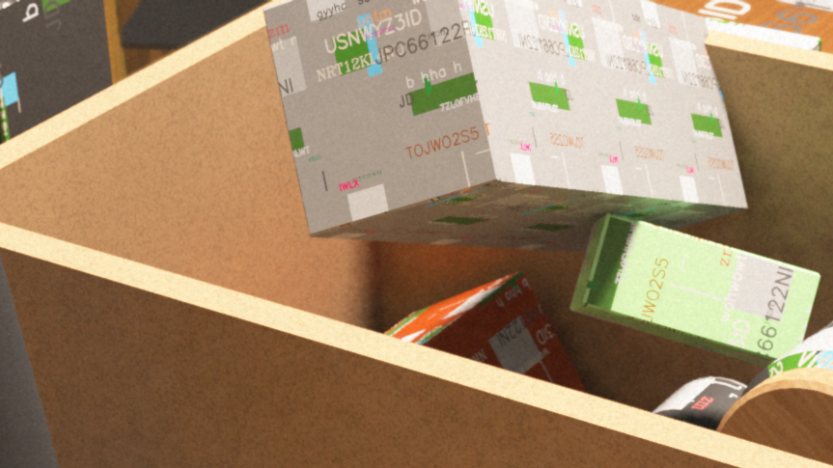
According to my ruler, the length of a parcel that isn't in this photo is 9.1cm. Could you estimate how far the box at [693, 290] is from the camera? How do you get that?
True size ~ 7.6 cm
Edges: (584, 259), (806, 324)
Size in pixels = sqrt((806 - 584)**2 + (324 - 259)**2) = 231 px
Focal length ~ 2490 px
Distance = focal length * true size / size in pixels = 2490 * 7.6 / 231 = 81.9 cm
